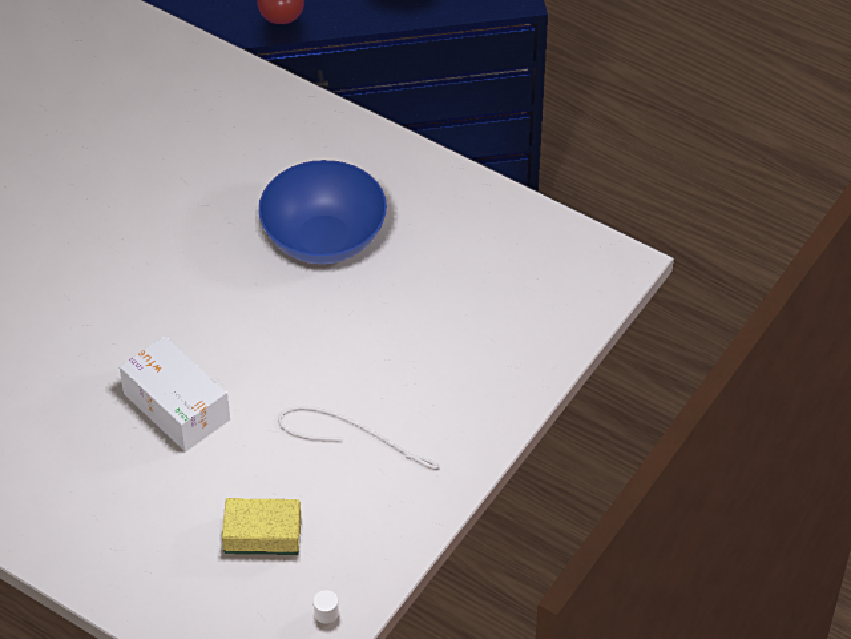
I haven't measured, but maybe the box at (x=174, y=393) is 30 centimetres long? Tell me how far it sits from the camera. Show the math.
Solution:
Actual span ≈ 13.8 cm
Edges: (135, 356), (215, 430)
Apparent span = √((215 - 135)² + (430 - 356)²) = 109 px
Focal length ≈ 2250 px
Depth = focal length · actual span / apparent span = 2250 · 13.8 / 109 = 284.9 cm
